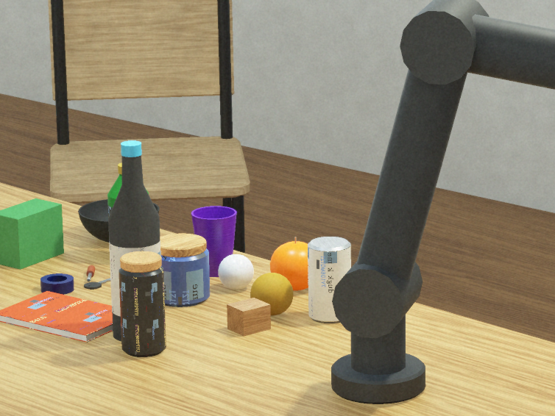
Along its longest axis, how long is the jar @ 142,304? ~16 centimetres
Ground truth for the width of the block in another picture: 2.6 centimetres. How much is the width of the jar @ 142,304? ~6 centimetres
